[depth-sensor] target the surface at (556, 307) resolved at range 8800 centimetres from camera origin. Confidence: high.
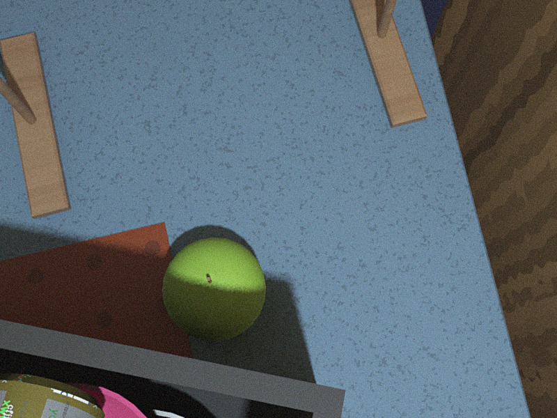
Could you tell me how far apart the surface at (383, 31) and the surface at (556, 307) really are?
31.7 centimetres

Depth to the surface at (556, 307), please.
That 8800 centimetres doesn't fit this picture. I'd estimate 67.3 centimetres.

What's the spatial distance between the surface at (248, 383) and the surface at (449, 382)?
26.4 centimetres

